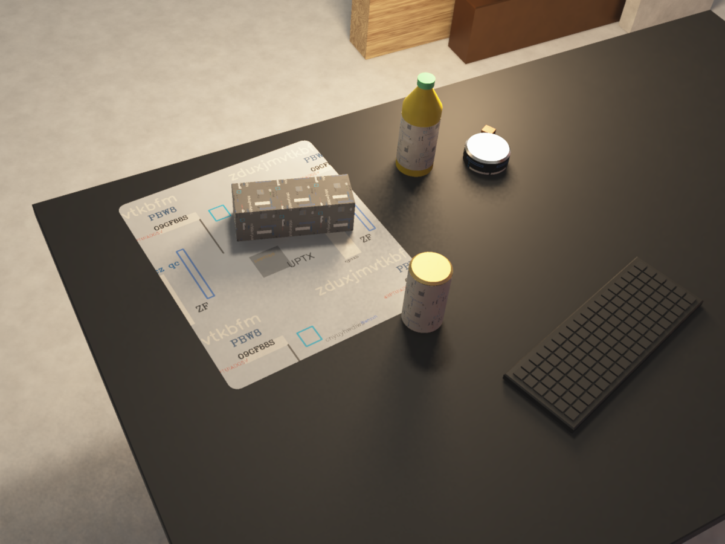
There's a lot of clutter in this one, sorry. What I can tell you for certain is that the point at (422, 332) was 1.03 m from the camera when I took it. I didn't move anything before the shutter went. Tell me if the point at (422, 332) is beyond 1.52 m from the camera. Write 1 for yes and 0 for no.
0
